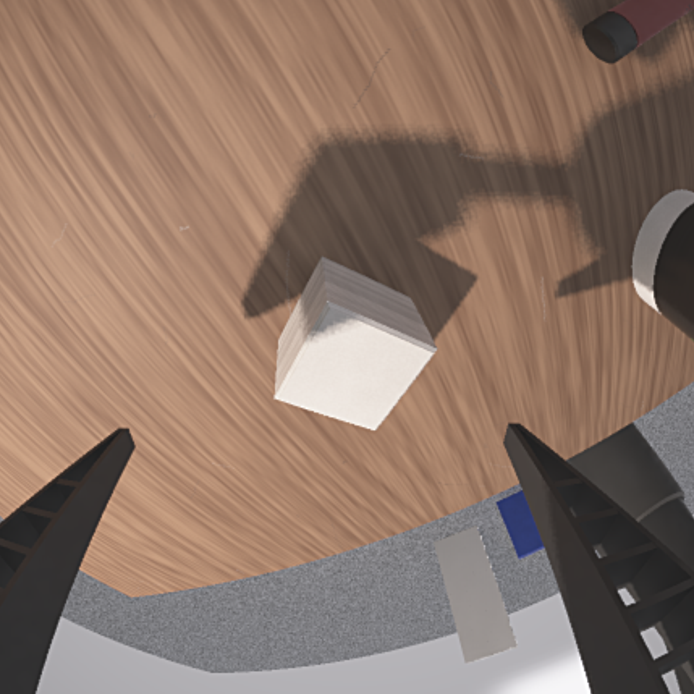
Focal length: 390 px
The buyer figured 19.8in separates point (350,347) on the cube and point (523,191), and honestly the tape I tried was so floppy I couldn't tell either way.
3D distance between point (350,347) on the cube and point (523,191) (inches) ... 3.3
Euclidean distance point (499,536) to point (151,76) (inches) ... 95.3
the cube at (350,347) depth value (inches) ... 4.2
